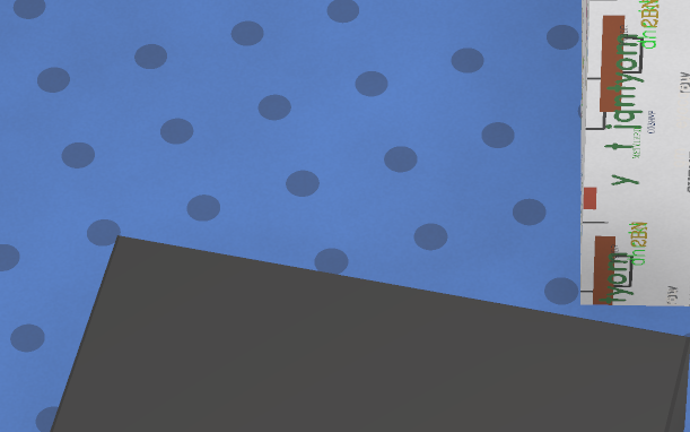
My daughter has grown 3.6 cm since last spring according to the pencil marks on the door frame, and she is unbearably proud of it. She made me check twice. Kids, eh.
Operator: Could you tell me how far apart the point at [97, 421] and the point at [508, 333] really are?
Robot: Close to 8.7 cm.
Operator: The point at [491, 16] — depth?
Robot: Looks like 96.6 cm.
